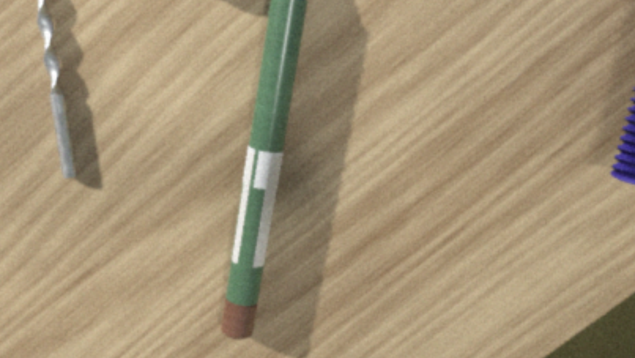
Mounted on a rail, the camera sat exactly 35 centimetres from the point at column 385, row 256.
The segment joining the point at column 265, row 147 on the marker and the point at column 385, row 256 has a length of 8.1 centimetres.
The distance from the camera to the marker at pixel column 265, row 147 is 31.5 centimetres.
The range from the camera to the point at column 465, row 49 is 32.8 centimetres.
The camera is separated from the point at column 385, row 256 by 35 centimetres.
